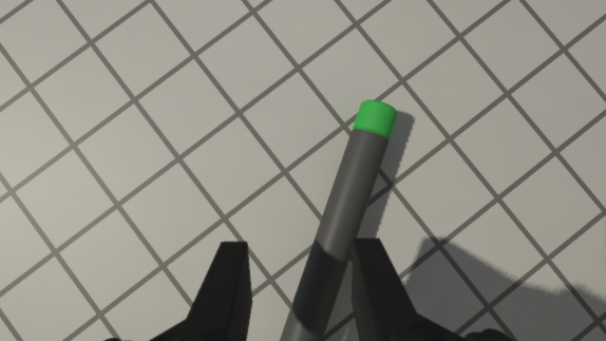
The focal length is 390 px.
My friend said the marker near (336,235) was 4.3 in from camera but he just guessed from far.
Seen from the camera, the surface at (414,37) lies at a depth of 6 in.
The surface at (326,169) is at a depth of 5.8 in.
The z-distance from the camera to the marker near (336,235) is 5.2 in.
